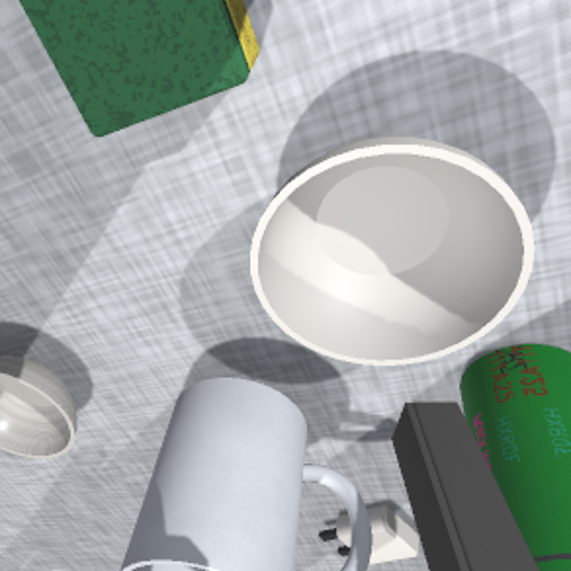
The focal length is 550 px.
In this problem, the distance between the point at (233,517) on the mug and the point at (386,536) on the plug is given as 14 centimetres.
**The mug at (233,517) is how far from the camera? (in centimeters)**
22.6 centimetres

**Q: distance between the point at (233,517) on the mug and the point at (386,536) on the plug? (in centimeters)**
14 centimetres

